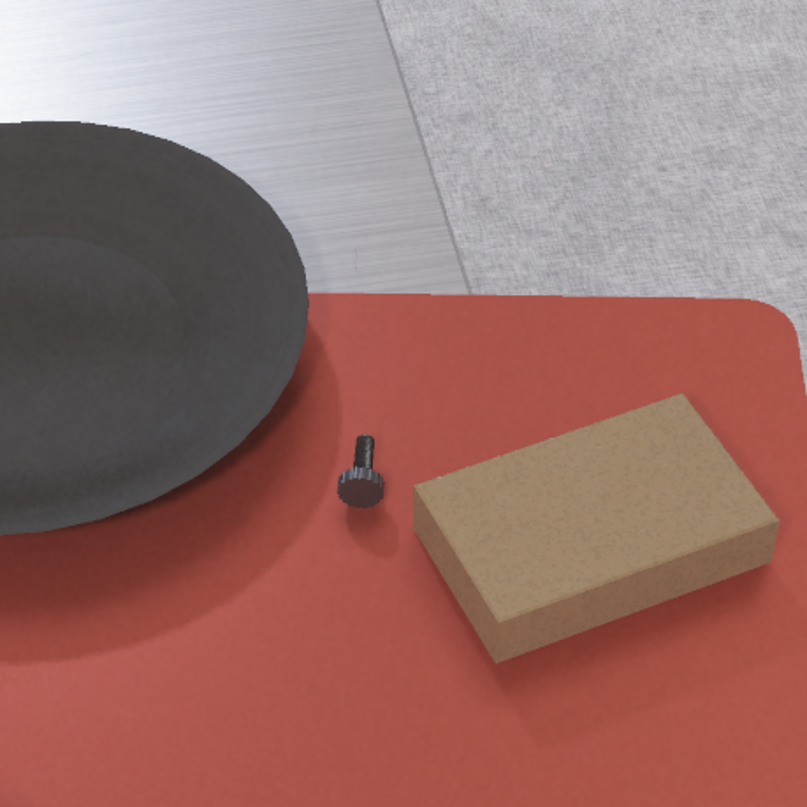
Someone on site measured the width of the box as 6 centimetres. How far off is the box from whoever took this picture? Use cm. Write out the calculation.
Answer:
Physical size = 6.0 cm, as given
Opposite edges: (563, 434), (629, 612)
Size in pixels = √((629 - 563)² + (612 - 434)²) = 190 px
Focal length ≈ 2200 px
Distance from the camera = focal length · physical size / size in pixels = 2200 · 6.0 / 190 = 69.5 cm
